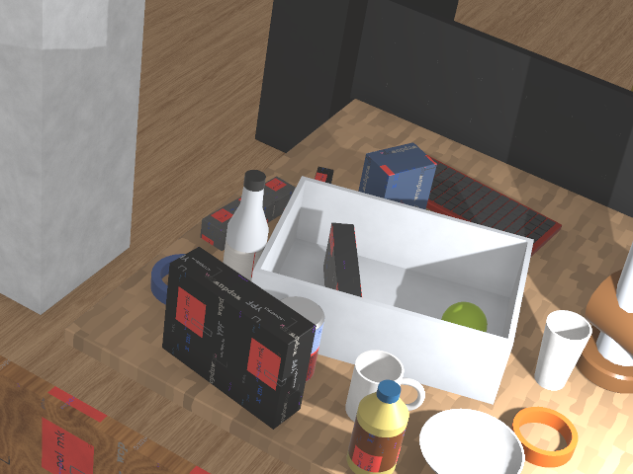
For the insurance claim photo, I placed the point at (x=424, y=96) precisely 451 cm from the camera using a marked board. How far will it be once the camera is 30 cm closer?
421 cm

